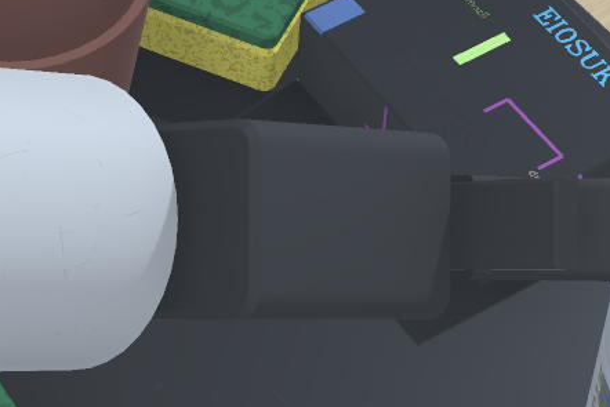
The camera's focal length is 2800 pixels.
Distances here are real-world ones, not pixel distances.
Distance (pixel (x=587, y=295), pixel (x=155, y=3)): 5.8 in
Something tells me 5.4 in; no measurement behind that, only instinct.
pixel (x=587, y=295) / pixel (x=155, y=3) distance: 5.8 in
